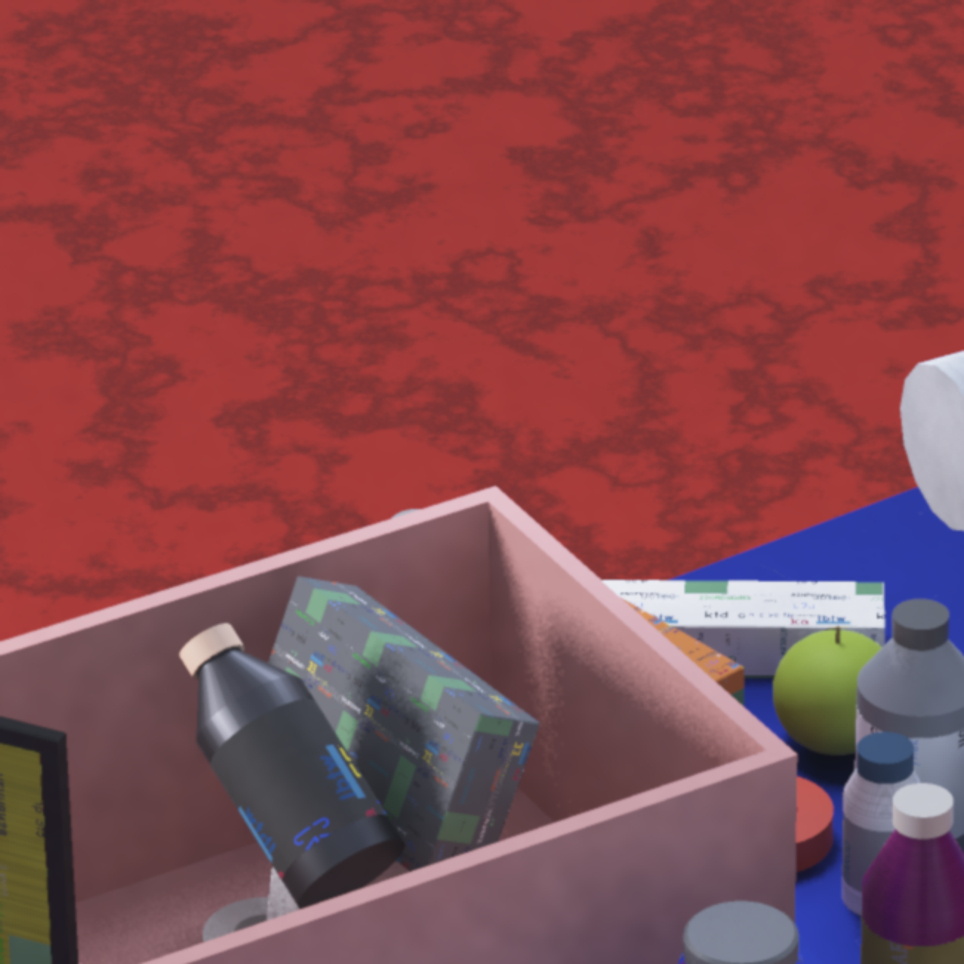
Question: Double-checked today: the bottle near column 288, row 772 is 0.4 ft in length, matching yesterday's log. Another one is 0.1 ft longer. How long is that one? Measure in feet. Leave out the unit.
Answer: 0.5

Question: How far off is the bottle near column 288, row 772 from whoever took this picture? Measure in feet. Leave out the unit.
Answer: 9.3

